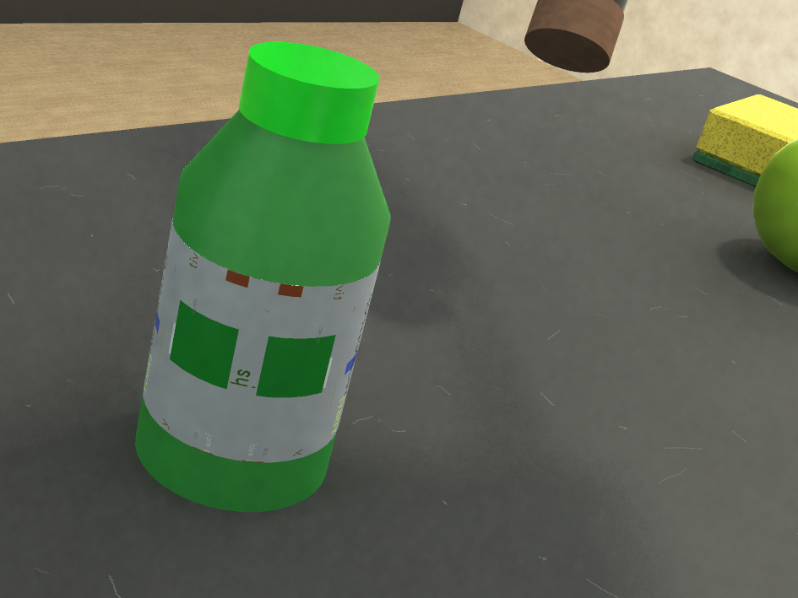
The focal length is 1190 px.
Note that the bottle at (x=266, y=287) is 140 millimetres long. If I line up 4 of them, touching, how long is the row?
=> Going by the figure you gave, it's 560 millimetres.
